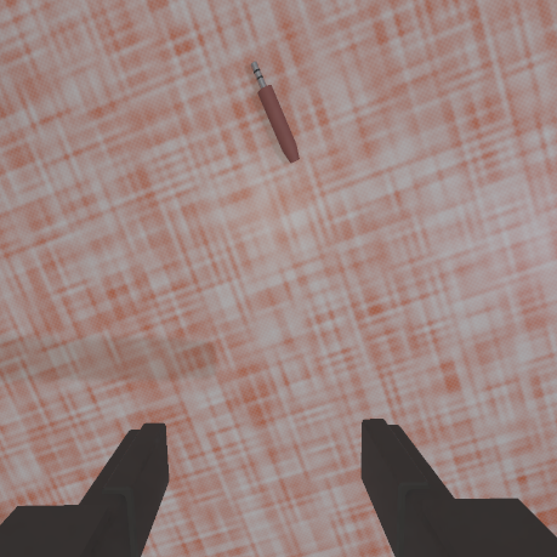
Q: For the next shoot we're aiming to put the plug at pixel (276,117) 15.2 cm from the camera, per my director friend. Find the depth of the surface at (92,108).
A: 20.8 cm
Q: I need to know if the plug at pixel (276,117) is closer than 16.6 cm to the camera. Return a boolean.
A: false
